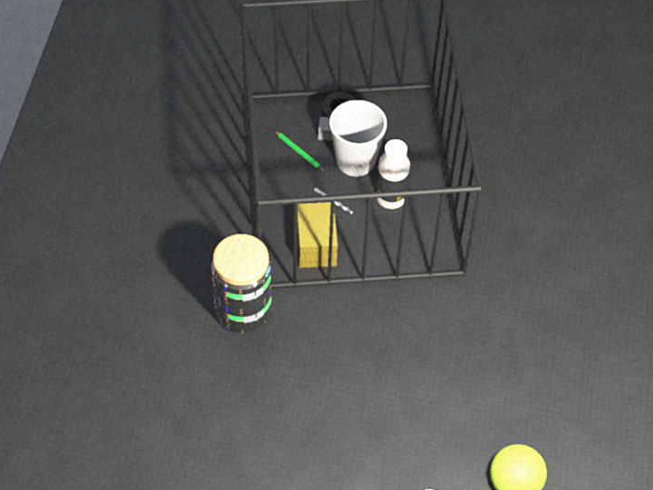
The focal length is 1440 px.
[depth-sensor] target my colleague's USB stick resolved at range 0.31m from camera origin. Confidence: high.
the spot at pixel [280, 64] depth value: 2.27m
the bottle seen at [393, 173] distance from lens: 2.06m
